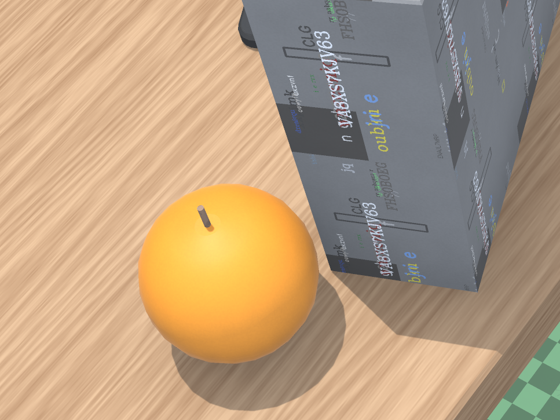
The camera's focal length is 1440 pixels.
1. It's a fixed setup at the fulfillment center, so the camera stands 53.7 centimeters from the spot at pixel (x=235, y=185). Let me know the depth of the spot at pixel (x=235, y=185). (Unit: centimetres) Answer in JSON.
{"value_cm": 53.7}
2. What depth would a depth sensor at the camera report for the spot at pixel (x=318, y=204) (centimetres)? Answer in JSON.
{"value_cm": 53.4}
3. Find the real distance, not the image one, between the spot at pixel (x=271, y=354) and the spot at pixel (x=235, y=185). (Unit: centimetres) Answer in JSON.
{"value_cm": 6.8}
